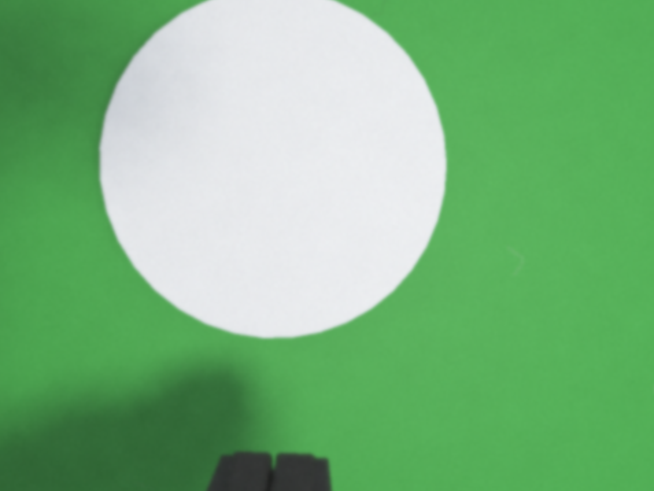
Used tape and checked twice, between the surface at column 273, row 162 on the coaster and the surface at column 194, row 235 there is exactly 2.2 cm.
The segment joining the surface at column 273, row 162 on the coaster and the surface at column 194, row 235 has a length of 2.2 cm.
